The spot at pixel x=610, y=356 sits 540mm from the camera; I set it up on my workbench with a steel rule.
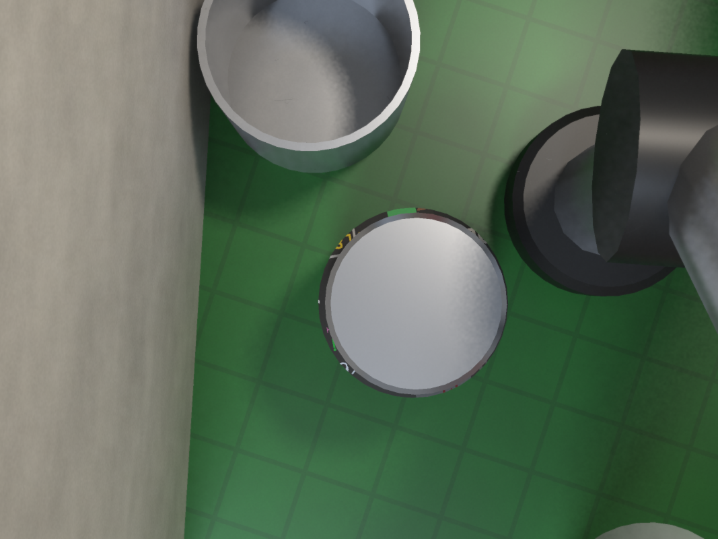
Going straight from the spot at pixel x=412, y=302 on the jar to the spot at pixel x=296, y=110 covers 137mm.
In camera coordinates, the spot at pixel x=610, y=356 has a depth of 540mm.
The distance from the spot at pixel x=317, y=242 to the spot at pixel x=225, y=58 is 87mm.
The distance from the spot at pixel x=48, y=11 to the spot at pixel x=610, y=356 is 349mm.
